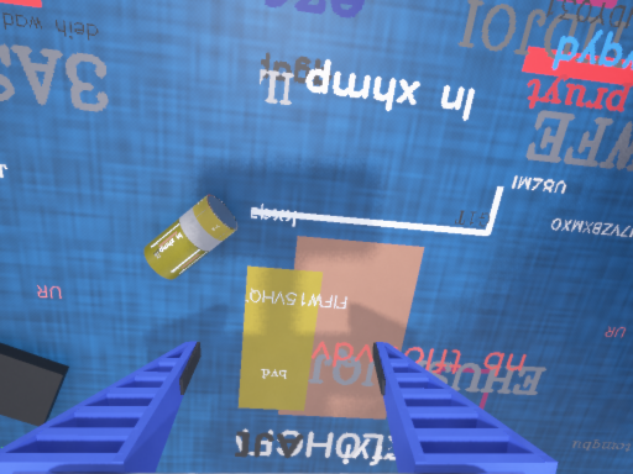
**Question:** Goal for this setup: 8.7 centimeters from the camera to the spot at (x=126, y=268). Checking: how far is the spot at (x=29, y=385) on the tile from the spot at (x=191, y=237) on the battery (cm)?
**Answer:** 16.6 cm

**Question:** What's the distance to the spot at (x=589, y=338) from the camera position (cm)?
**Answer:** 31.4 cm

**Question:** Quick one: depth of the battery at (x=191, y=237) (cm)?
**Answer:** 23.9 cm

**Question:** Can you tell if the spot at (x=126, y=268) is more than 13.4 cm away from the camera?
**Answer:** yes

